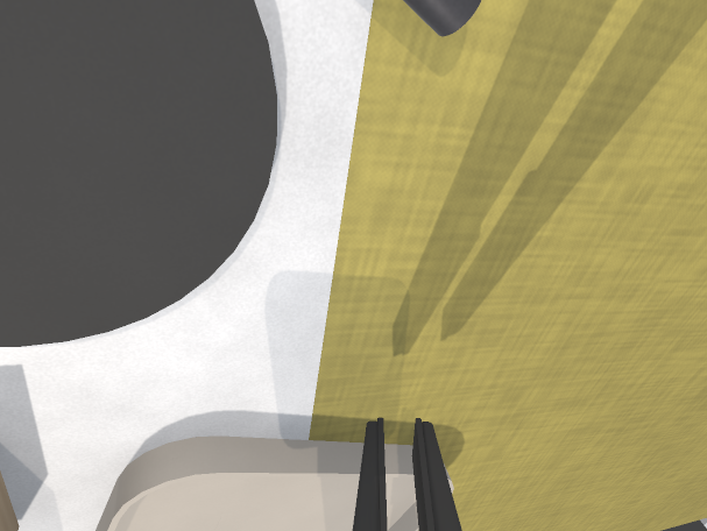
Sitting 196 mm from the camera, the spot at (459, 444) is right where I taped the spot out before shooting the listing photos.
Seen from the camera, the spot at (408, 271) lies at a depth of 126 mm.
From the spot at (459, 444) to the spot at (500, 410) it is 24 mm.
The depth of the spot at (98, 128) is 80 mm.
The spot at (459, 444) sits 196 mm from the camera.
